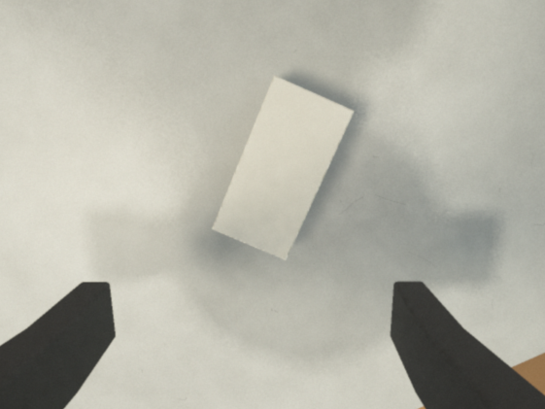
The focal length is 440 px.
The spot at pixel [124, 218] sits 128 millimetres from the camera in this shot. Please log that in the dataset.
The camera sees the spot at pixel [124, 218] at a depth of 128 millimetres.
